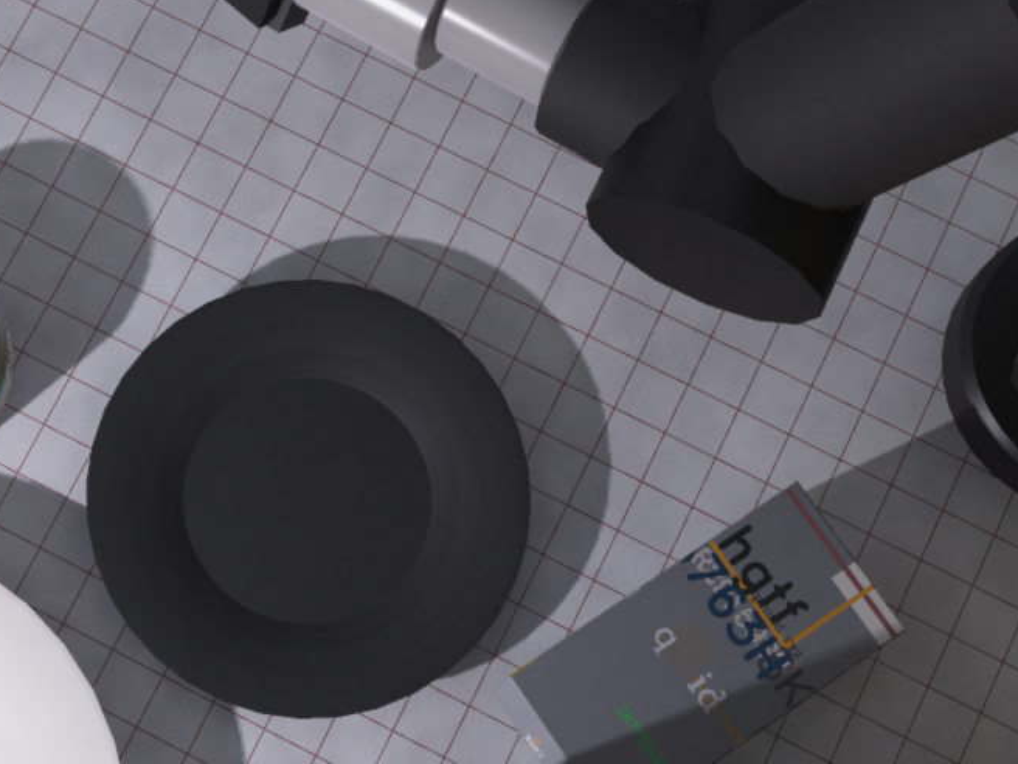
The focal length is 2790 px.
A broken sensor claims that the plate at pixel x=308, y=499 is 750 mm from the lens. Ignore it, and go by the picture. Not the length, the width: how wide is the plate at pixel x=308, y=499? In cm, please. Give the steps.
Depth ≈ 108.3 cm
Endpoints: (110, 400), (506, 598)
Size in the image = √((506 − 110)² + (598 − 400)²) = 443 px
Real size = depth × size in the image ÷ focal length = 108.3 × 443 ÷ 2790 = 17.2 cm
